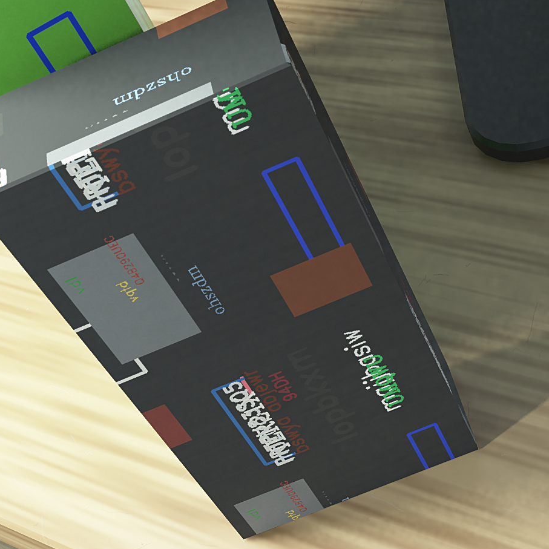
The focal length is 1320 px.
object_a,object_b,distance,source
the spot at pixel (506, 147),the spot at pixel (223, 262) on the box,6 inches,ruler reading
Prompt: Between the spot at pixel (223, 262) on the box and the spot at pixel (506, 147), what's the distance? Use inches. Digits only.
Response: 6

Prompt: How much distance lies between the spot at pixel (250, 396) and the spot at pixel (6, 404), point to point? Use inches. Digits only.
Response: 5.4

